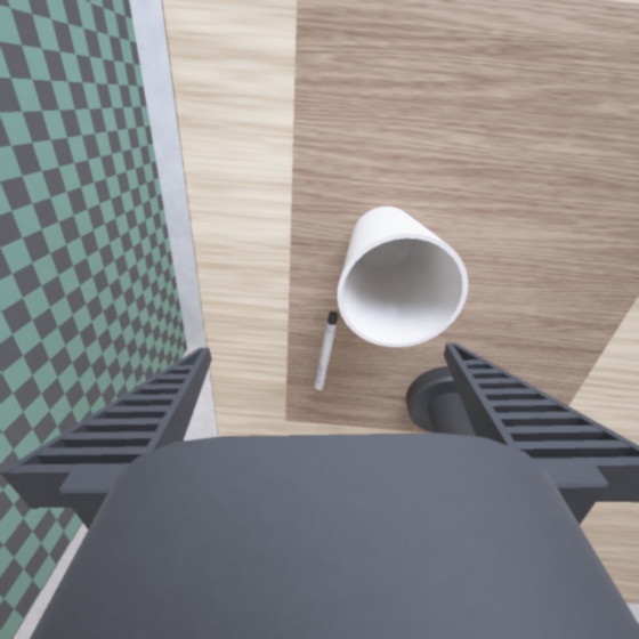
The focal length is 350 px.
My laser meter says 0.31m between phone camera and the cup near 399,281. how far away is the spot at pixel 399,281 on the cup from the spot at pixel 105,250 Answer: 0.716m.
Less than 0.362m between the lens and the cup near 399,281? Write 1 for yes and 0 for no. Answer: 1
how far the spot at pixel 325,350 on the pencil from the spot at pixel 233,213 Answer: 0.169m.
